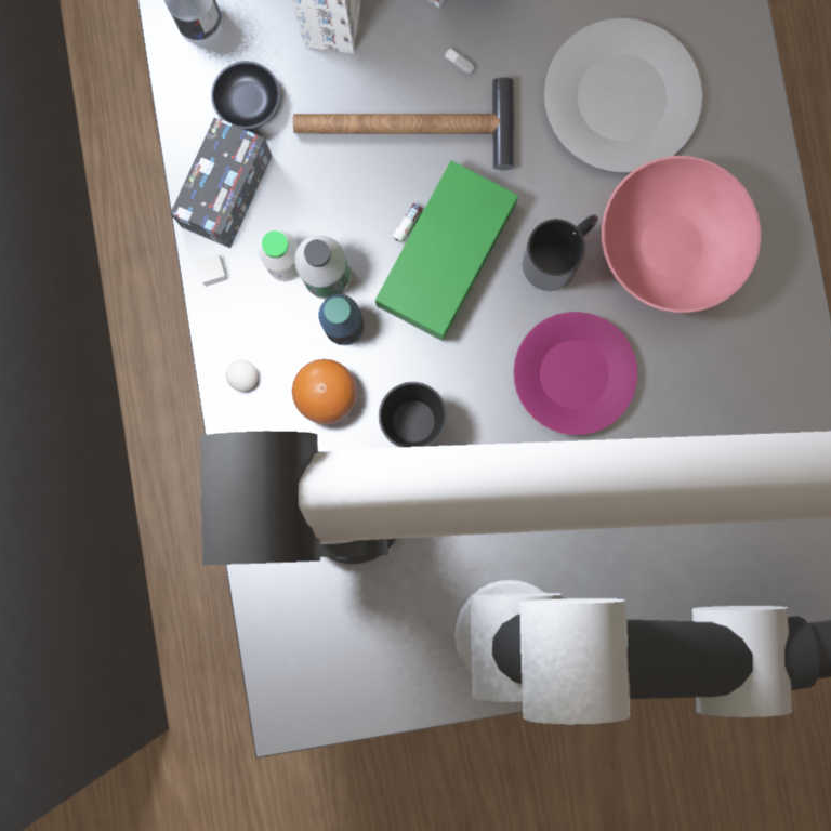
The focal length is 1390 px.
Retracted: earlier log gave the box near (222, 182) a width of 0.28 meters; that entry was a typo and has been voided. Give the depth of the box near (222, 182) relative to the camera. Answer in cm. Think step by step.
Real size ≈ 8.2 cm
Edge pixels: (191, 168), (253, 196)
Apparent size = √((253 − 191)² + (196 − 168)²) = 68 px
Distance from the camera = focal length × real size / apparent size = 1390 × 8.2 / 68 = 167.6 cm
